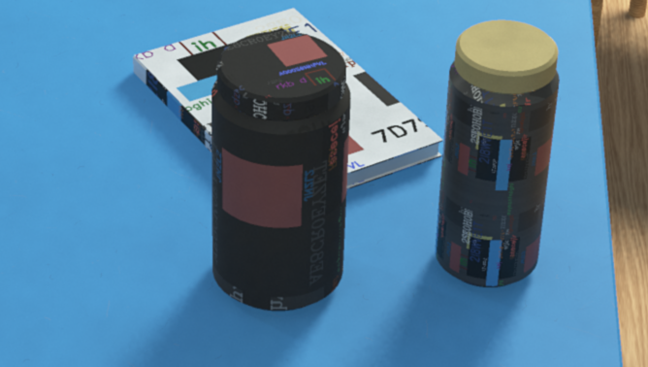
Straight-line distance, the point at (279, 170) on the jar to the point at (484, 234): 5.3 inches.
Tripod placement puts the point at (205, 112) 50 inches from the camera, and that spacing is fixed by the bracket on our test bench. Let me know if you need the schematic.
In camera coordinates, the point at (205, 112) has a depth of 50 inches.
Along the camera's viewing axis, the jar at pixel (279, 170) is 41.9 inches out.
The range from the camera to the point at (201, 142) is 49.8 inches.
